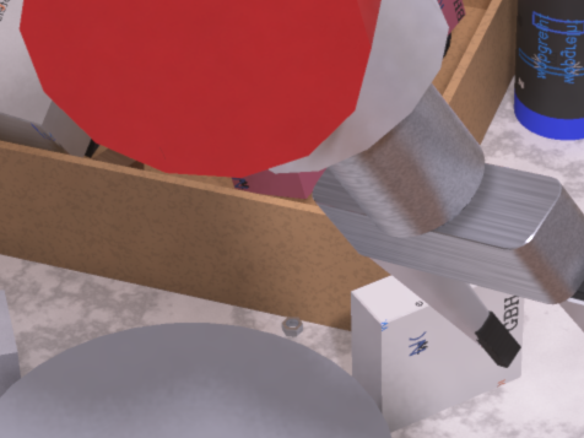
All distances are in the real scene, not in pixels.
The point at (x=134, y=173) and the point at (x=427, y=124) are 49.7 centimeters apart.
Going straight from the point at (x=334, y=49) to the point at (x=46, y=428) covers 55.7 centimeters.
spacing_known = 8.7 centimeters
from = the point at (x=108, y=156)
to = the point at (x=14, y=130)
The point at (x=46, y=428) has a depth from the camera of 128 centimeters.
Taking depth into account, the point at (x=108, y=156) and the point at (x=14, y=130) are 8.7 centimeters apart.
